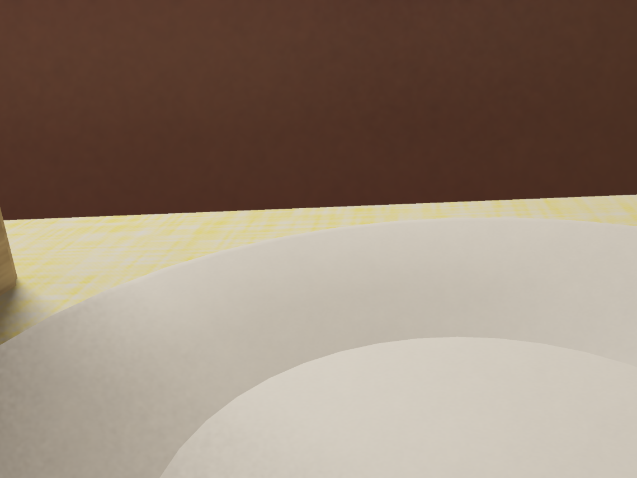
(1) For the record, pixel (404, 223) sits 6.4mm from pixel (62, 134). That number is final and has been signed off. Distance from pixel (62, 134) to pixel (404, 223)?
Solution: I think there's been a mix-up: it looks like 367mm, not 6.4mm.
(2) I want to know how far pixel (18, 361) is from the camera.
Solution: 120mm
